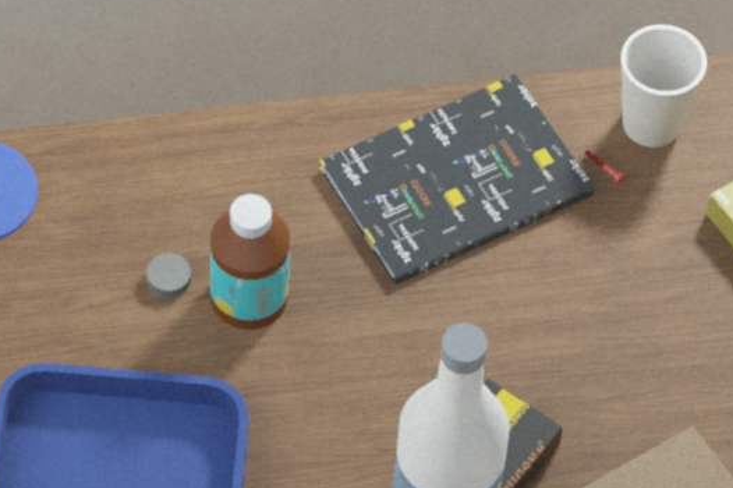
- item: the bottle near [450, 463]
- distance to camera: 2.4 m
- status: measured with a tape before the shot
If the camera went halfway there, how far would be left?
1.2 m.
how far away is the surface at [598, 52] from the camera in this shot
3.38 m.
